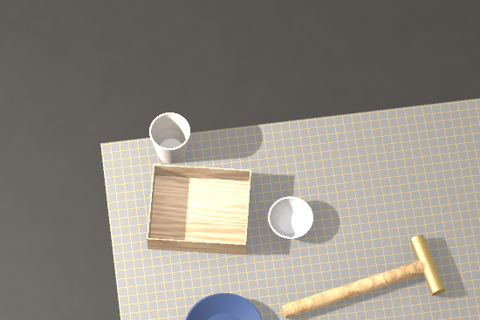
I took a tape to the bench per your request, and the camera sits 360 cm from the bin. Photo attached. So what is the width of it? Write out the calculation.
Depth ≈ 360.0 cm (as stated)
Edge pixels: (150, 206), (248, 212)
Size in pixels = √((248 - 150)² + (212 - 206)²) = 98 px
Focal length ≈ 1980 px
Physical size = depth × size in pixels / focal length = 360.0 × 98 / 1980 = 17.8 cm
